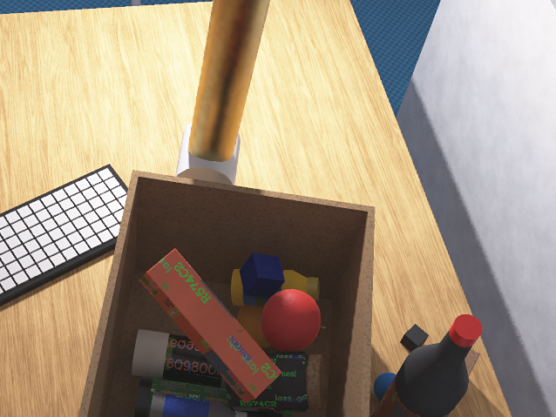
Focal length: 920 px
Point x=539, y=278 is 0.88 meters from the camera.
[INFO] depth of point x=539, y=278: 0.88 meters
